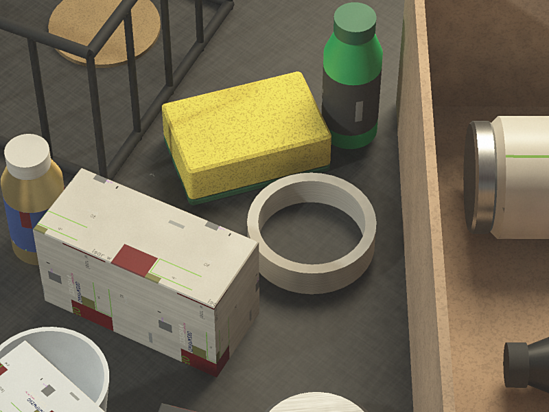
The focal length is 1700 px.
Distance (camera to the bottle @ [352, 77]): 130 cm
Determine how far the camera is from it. 130 cm
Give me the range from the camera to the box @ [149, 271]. Approx. 117.7 cm
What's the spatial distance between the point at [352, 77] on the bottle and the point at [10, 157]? Approx. 27 cm
